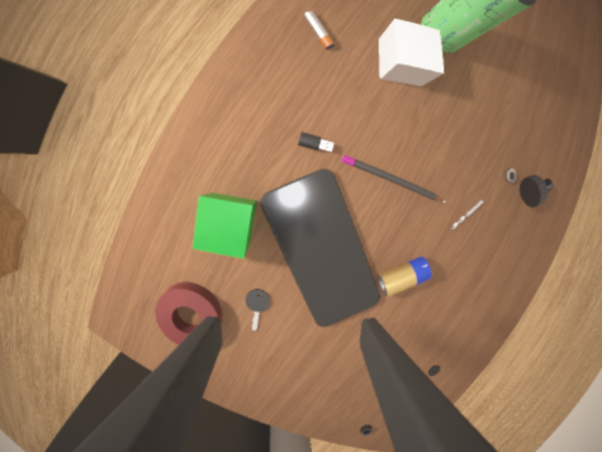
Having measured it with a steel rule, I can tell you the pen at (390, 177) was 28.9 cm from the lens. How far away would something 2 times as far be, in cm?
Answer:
57.8
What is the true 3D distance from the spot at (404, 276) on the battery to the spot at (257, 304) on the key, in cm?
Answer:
16.9
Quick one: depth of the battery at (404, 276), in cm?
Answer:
29
